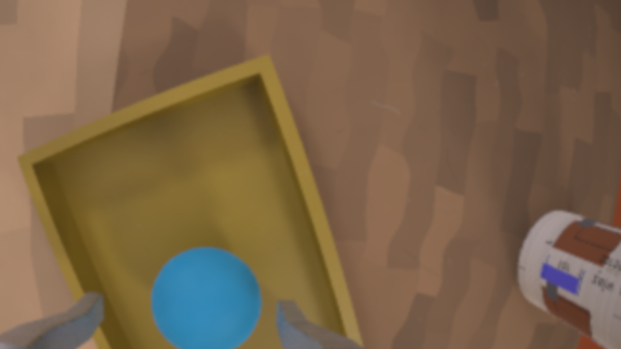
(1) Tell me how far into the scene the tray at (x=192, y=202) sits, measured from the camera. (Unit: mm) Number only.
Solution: 163
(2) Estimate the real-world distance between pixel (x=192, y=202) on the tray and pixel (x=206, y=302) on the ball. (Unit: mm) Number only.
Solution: 50
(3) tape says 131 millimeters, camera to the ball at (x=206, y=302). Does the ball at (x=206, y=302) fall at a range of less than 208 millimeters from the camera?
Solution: Yes
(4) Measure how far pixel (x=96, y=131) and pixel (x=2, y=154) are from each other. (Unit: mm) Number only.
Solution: 66
